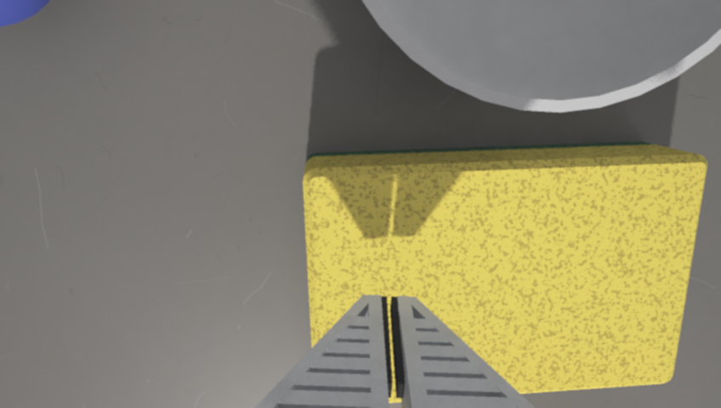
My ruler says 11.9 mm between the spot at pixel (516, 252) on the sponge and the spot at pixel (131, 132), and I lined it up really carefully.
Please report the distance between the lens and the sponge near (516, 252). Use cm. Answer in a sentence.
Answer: It's about 14 cm away.
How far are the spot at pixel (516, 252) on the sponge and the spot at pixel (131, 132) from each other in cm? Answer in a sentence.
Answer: 11.9 mm can't be right. It looks like about 11.9 cm.
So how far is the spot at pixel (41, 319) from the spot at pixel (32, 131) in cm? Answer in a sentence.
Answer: That's roughly 6.2 cm.
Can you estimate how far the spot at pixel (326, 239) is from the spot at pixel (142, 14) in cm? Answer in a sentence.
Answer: They're about 8.3 cm apart.
